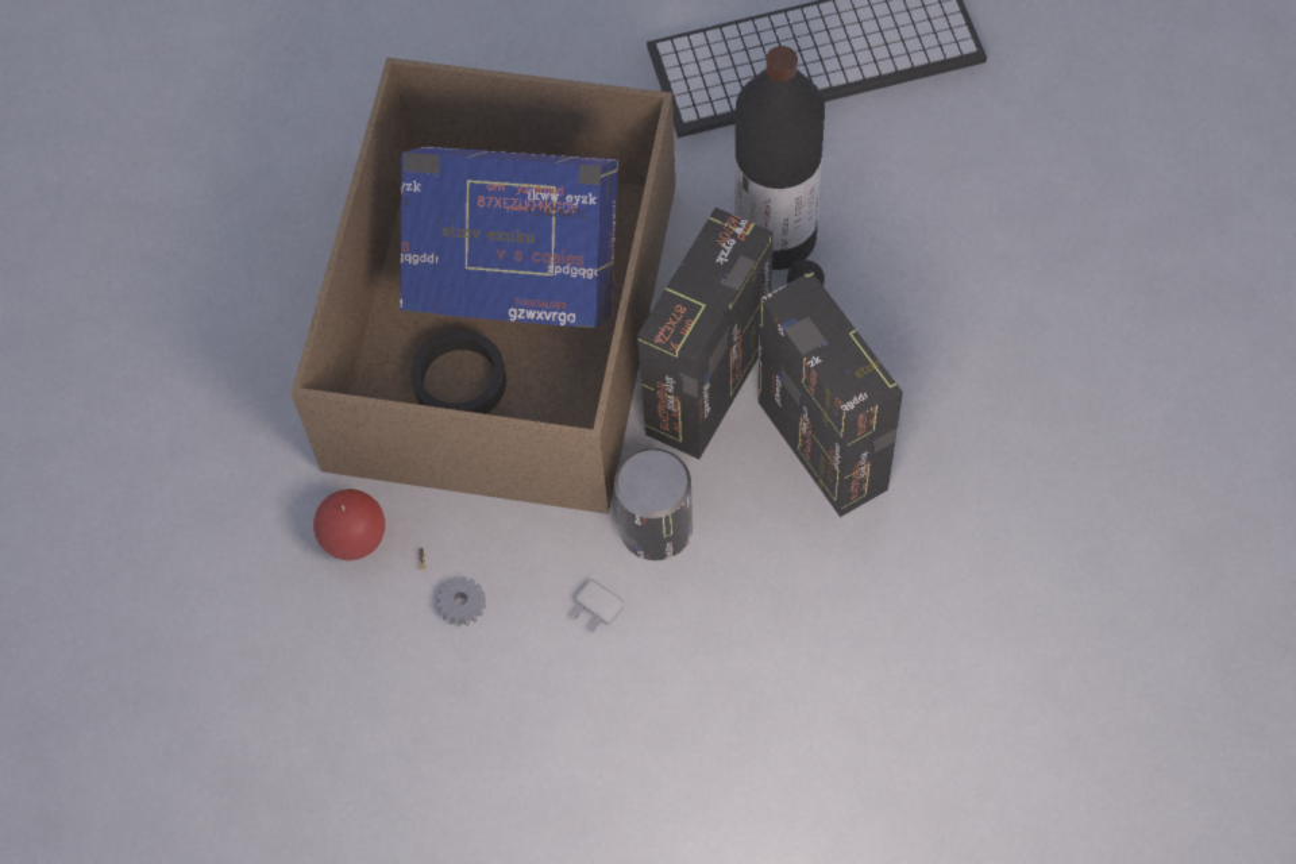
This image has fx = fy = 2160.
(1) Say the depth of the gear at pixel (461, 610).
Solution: 6.9 feet
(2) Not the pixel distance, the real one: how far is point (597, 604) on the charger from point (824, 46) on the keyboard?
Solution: 2.3 feet
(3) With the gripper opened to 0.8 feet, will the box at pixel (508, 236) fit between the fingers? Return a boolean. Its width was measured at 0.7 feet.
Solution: true
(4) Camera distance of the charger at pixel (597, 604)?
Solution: 7 feet
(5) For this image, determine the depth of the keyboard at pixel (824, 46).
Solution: 7.9 feet
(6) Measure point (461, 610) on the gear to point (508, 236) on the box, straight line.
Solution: 1.2 feet
